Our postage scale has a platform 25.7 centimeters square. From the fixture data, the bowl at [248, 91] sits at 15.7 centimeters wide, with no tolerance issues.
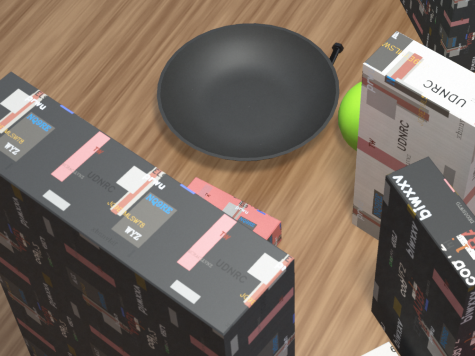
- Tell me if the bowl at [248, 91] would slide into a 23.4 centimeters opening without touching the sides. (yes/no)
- Yes.
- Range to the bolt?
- Roughly 99.1 centimeters.
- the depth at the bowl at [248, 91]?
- Roughly 96.7 centimeters.
